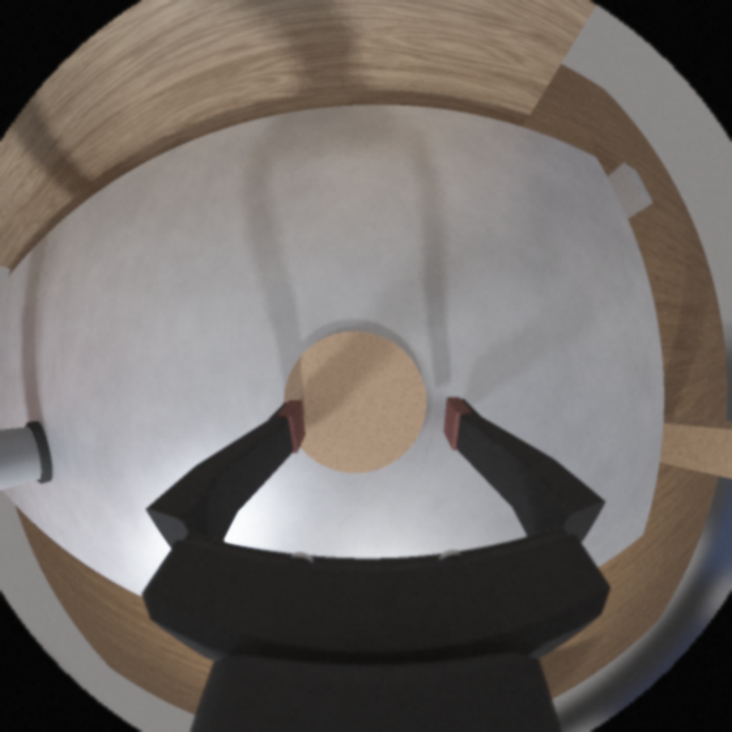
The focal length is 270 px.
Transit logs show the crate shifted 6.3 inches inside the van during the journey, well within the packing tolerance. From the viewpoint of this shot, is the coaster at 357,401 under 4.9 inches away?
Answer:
No
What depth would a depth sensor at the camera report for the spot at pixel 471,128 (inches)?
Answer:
7.4
